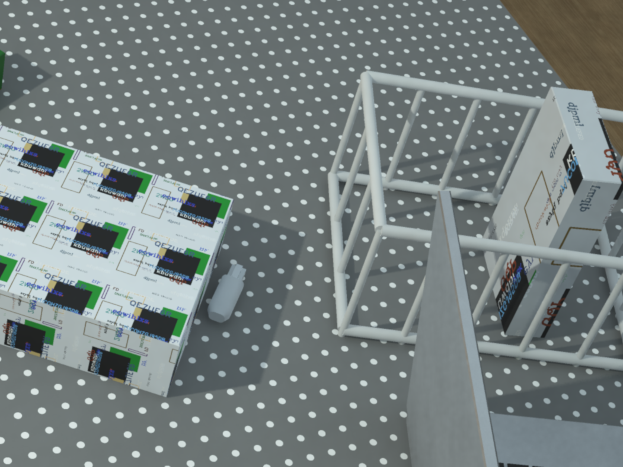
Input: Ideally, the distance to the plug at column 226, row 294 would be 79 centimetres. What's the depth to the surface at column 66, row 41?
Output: 128 centimetres
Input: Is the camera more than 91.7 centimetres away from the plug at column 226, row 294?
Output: yes
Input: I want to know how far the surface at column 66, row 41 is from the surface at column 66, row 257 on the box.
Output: 32.2 centimetres
